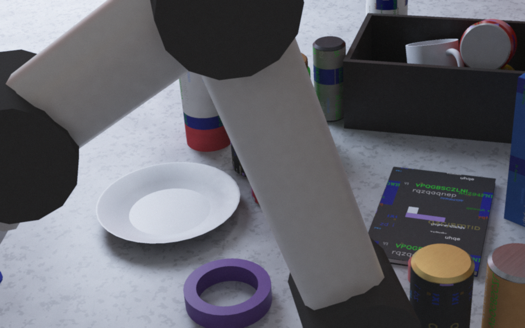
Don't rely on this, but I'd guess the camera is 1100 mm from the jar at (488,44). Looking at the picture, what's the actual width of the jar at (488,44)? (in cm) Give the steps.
Depth ~ 133.3 cm
Opposite edges: (460, 41), (516, 45)
Apparent size = sqrt((516 - 460)**2 + (45 - 41)**2) = 56 px
Focal length ~ 870 px
Real size = depth * apparent size / focal length = 133.3 * 56 / 870 = 8.6 cm
